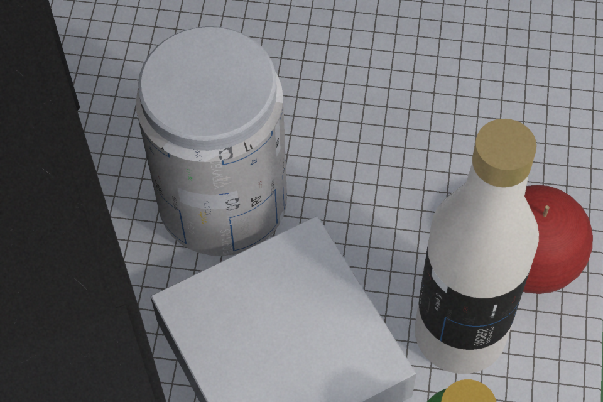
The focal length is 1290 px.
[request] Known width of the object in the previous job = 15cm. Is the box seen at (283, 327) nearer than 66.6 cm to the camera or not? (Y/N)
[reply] N
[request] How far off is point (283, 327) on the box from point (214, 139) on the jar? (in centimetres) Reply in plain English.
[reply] From point (214, 139) on the jar to point (283, 327) on the box it is 13.3 cm.
